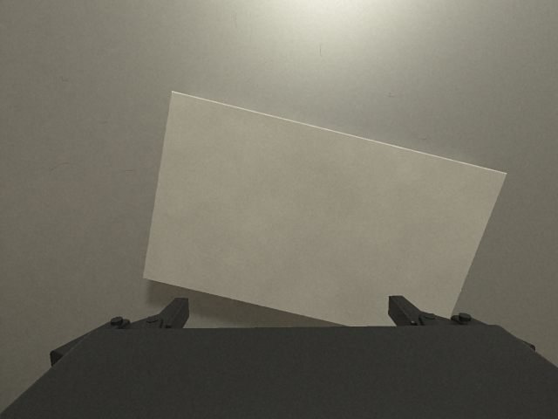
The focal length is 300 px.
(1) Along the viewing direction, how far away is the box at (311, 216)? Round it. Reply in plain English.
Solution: The camera sees the box at (311, 216) at a depth of 0.21 m.
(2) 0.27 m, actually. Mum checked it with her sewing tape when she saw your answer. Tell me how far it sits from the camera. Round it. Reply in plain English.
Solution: The distance between the lens and the box at (311, 216) is 0.27 m.
